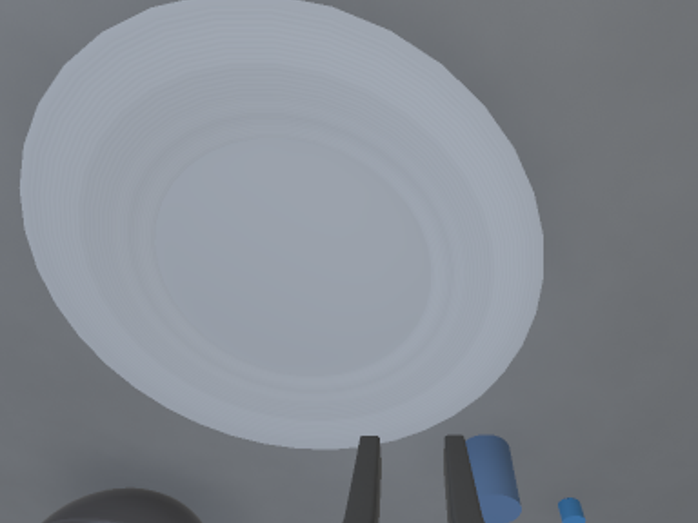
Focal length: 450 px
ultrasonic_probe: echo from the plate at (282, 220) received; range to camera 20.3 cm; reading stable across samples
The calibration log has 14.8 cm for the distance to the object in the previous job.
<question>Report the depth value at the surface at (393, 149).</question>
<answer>17.6 cm.</answer>
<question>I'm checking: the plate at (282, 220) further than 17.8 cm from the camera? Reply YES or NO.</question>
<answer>YES.</answer>
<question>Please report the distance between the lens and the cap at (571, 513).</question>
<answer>27.6 cm.</answer>
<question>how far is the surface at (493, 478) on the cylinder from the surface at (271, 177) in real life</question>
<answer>19.5 cm.</answer>
